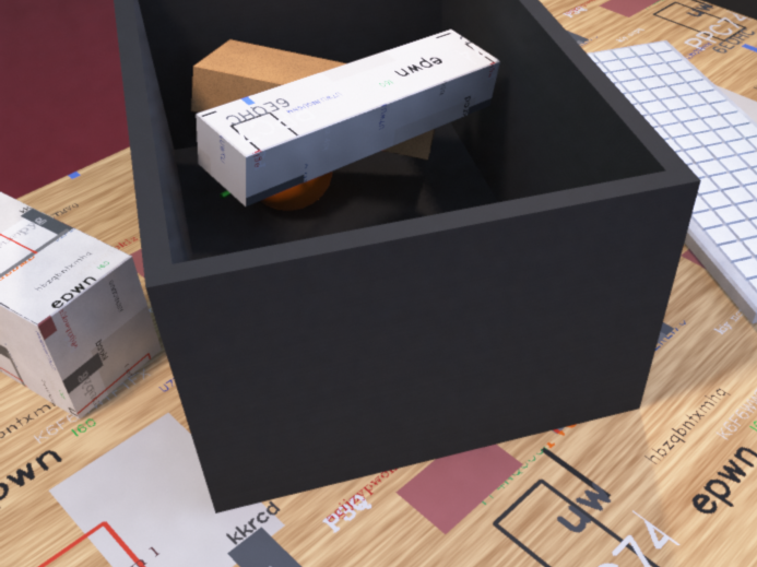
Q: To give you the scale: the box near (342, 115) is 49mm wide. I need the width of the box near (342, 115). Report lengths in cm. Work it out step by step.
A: Real size: about 4.9 cm (your figure)
There's nothing to calculate: the width is 4.9 cm.
